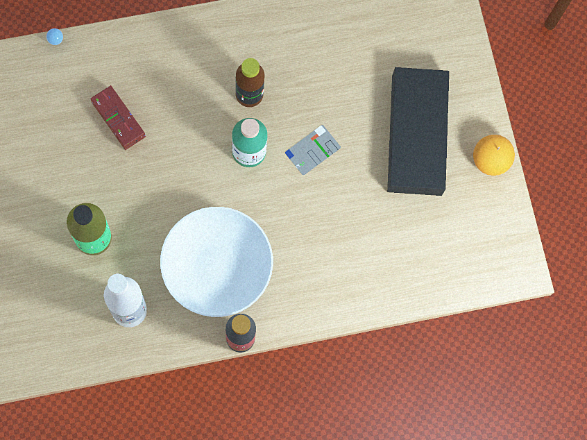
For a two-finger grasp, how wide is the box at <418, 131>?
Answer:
approx. 10 centimeters
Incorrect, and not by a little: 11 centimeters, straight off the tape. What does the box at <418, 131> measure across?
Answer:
11 centimeters
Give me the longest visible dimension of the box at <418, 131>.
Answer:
approx. 25 centimeters
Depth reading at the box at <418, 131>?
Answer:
approx. 243 centimeters
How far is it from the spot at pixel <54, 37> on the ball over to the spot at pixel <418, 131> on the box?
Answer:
approx. 74 centimeters
